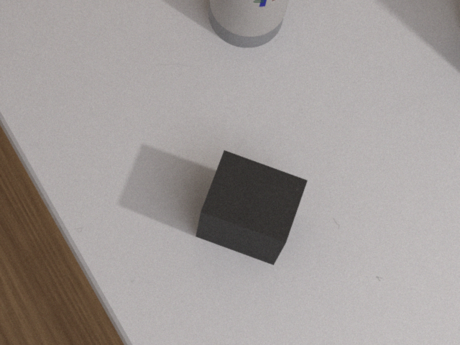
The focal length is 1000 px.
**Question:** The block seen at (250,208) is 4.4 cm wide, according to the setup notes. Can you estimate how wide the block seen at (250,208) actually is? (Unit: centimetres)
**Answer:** 4.4

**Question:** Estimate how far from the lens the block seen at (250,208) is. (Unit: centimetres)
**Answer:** 48.9

